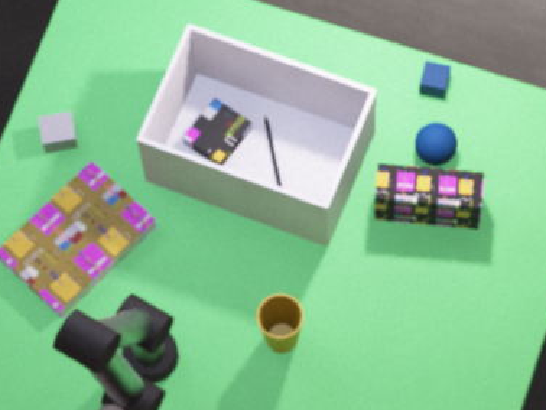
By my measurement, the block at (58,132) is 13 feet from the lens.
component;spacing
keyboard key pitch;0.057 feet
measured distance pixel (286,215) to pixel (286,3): 4 feet
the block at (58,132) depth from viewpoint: 13 feet
